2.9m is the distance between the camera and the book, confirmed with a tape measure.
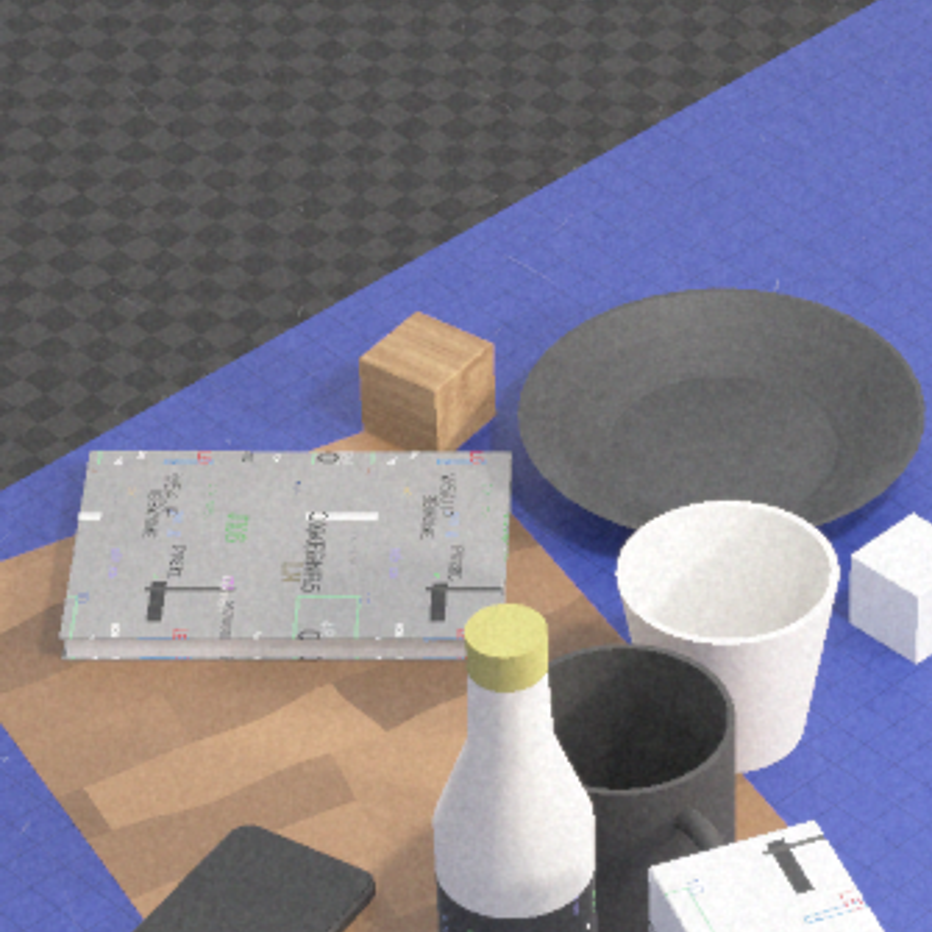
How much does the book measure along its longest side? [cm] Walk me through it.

Distance = 290.0 cm (your figure)
Edge pixels: (73, 556), (504, 556)
Span in pixels = 504 − 73 = 431 px
Focal length ≈ 5140 px
Actual span = distance × span in pixels ÷ focal length = 290.0 × 431 ÷ 5140 = 24.3 cm
